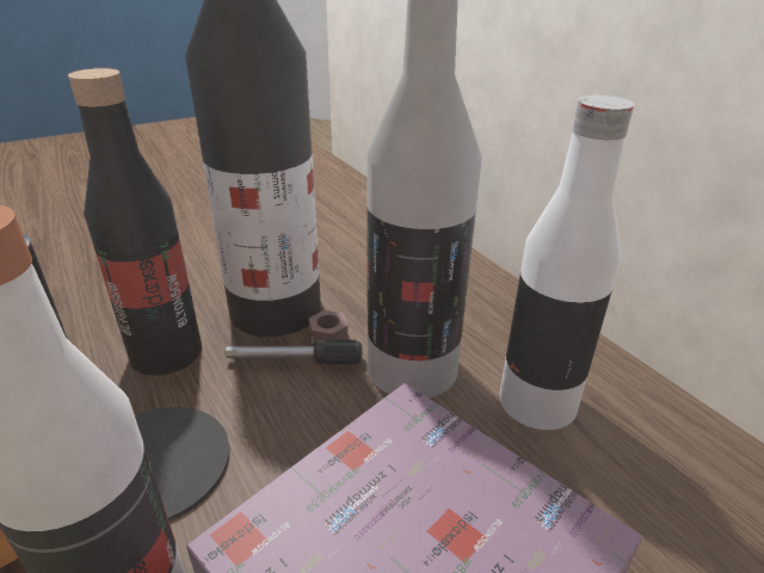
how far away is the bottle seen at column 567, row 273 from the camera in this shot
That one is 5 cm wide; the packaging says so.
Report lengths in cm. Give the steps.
Real span = 5.0 cm (given)
Opposite edges: (525, 248), (616, 273)
Span in pixels = sqrt((616 - 525)**2 + (273 - 248)**2) = 94 px
Focal length ~ 550 px
Depth = focal length * real span / span in pixels = 550 * 5.0 / 94 = 29.3 cm
